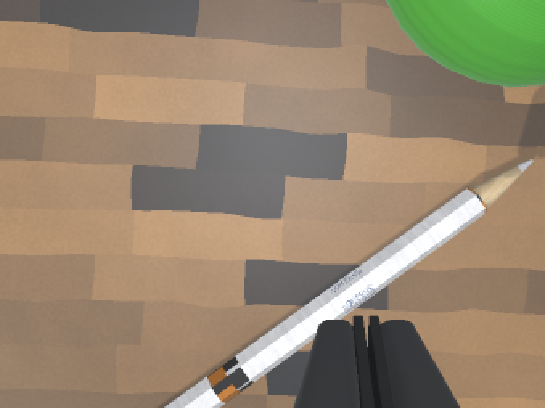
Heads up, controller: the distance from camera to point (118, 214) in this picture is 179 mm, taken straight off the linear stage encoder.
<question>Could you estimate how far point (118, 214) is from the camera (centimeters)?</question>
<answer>17.9</answer>
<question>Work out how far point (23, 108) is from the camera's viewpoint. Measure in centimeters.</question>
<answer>17.7</answer>
